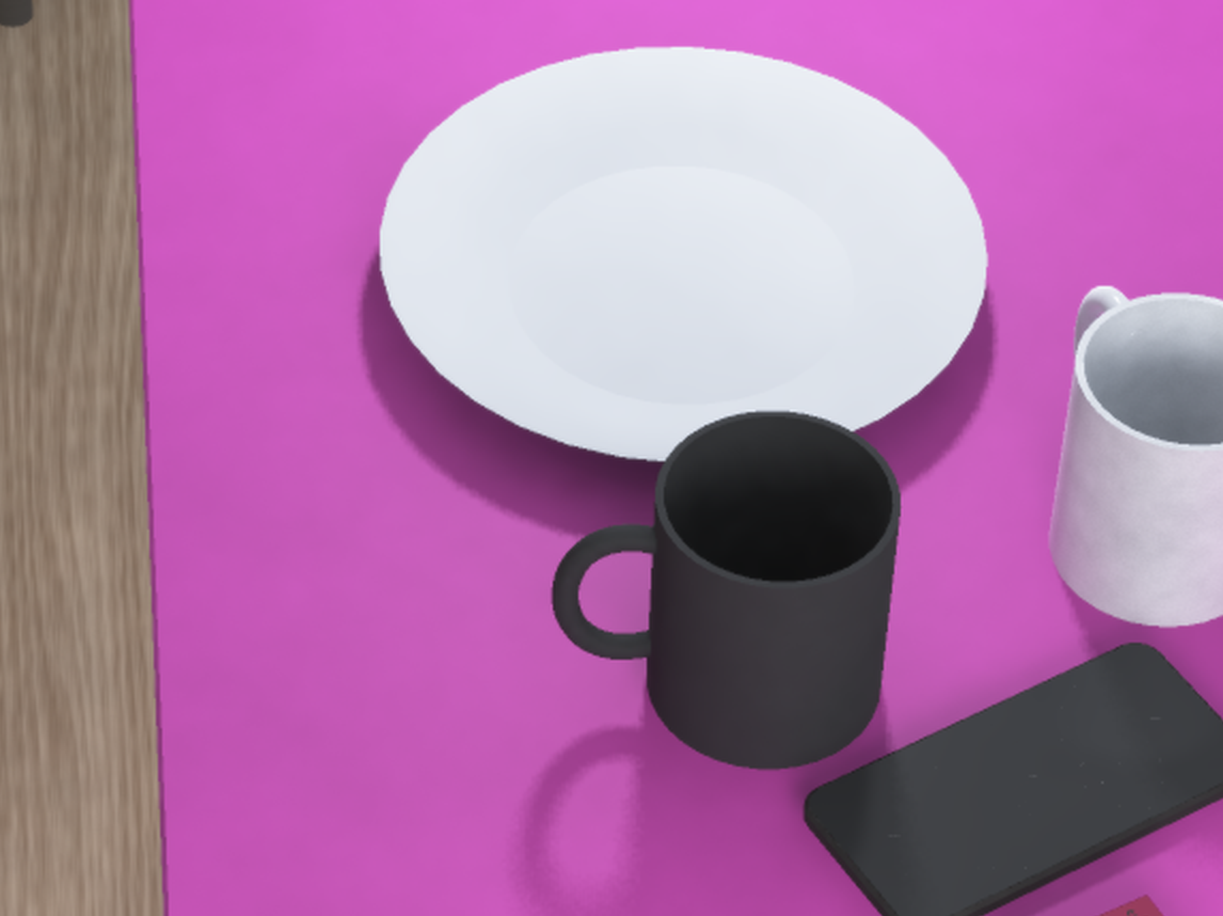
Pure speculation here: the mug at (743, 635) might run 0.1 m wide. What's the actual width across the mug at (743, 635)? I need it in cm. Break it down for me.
Depth ≈ 156.6 cm
Endpoints: (653, 704), (889, 468)
Size in the image = sqrt((889 - 653)^2 + (704 - 468)^2) = 334 px
Focal length ≈ 4280 px
Actual size = depth * size in the image / focal length = 156.6 * 334 / 4280 = 12.2 cm
